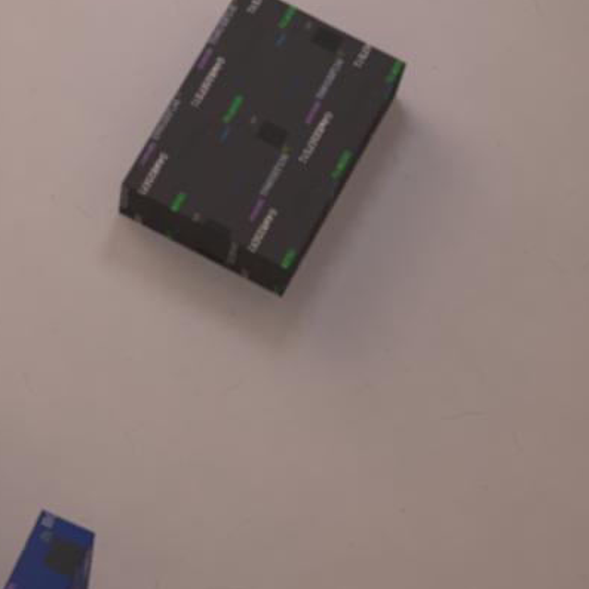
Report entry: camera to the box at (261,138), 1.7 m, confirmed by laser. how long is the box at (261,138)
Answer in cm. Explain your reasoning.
Distance from the camera ~ 170.0 cm (from the question)
Edge pixels: (195, 250), (324, 23)
Apparent size = sqrt((324 - 195)**2 + (250 - 23)**2) = 261 px
Focal length ~ 2430 px
Physical size = distance from the camera * apparent size / focal length = 170.0 * 261 / 2430 = 18.3 cm
